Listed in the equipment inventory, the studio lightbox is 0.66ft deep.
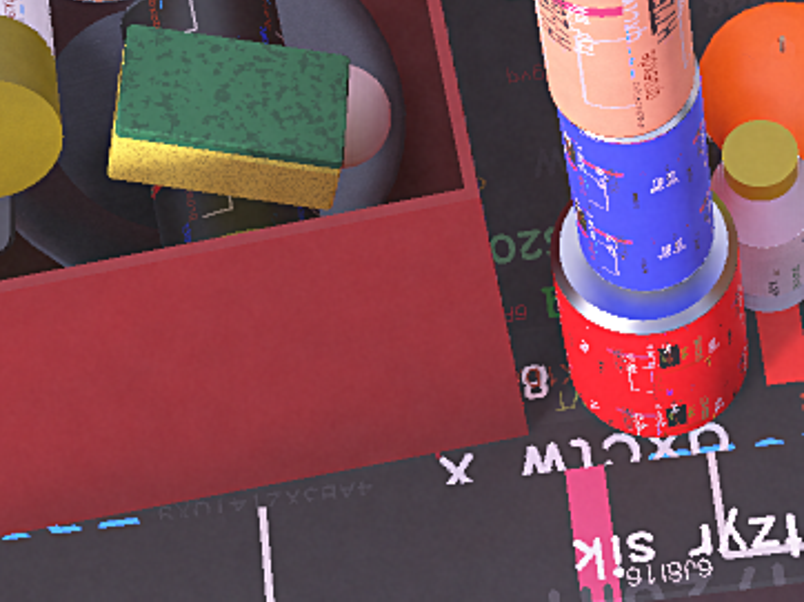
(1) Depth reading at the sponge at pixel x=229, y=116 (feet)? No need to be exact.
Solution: 5
